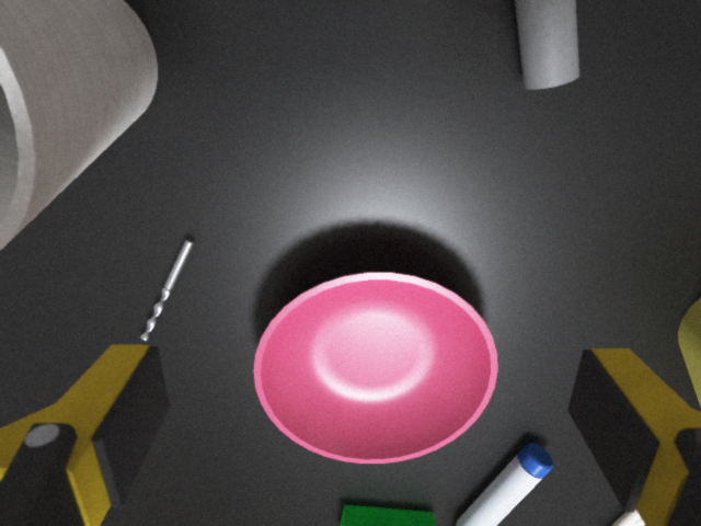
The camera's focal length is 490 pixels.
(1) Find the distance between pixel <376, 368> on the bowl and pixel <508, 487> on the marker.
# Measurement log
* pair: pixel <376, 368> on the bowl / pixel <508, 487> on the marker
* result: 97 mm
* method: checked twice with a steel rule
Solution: 97 mm.
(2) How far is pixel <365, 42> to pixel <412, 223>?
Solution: ~68 mm.
